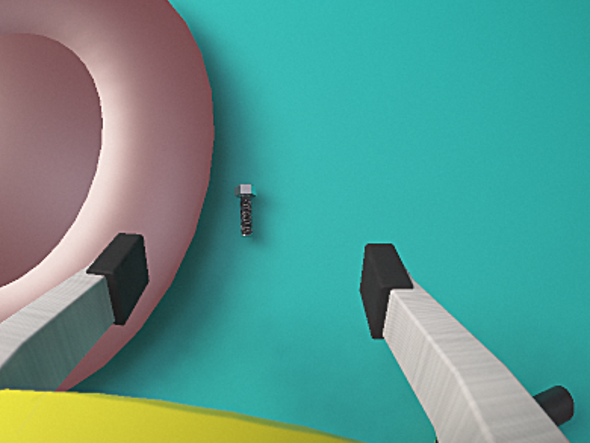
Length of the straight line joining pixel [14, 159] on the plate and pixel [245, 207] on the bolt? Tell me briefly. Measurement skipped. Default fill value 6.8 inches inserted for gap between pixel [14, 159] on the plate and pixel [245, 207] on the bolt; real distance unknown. From pixel [14, 159] on the plate to pixel [245, 207] on the bolt it is 4.4 inches.
